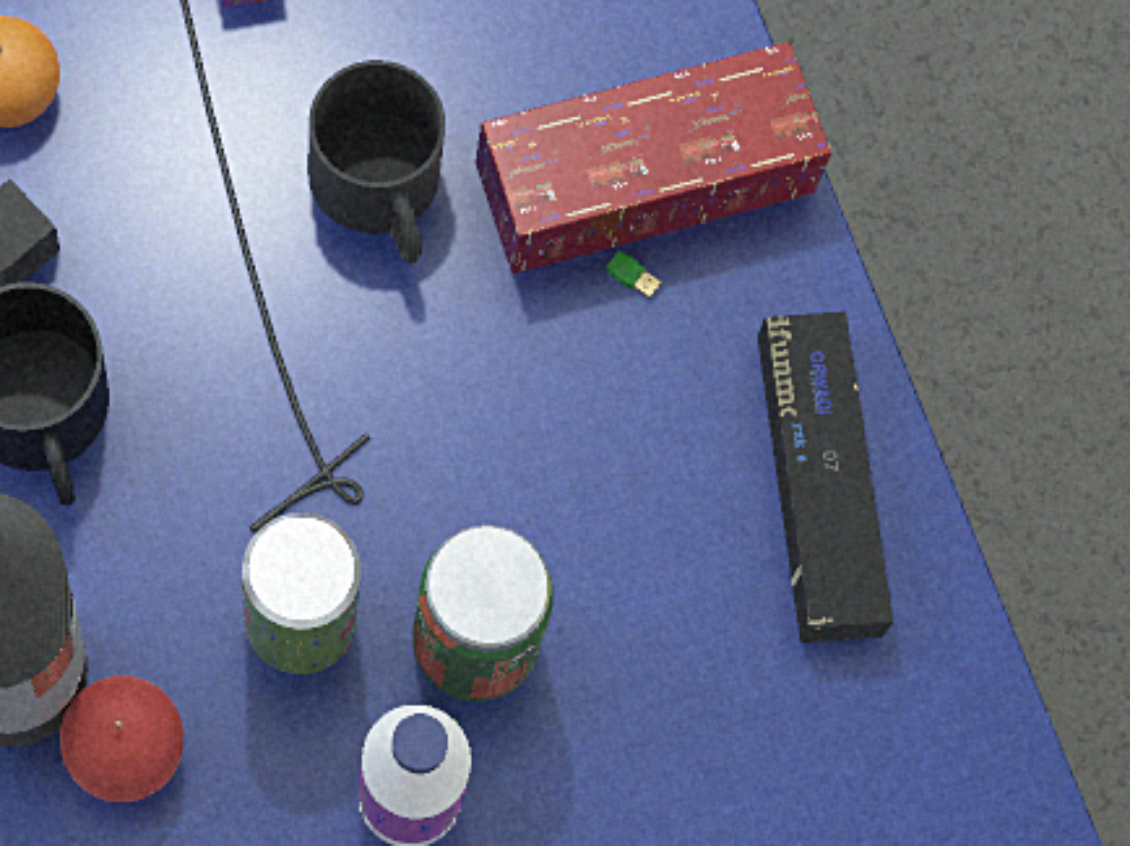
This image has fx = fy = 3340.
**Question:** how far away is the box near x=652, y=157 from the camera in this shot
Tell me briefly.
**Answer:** Relative to the camera, the box near x=652, y=157 sits at a depth of 2 m.

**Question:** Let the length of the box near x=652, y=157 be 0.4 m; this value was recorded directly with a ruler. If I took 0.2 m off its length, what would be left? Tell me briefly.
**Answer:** Going by the figure you gave, it's 0.2 m.

